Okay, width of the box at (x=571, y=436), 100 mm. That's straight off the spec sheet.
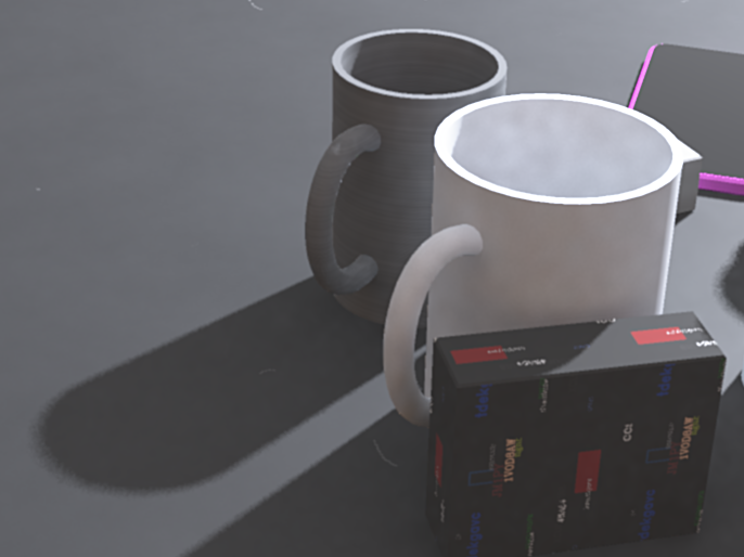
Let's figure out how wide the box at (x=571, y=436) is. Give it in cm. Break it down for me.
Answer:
Actual span = 10.0 cm (your figure)
There's nothing to calculate: the width is 10.0 cm.
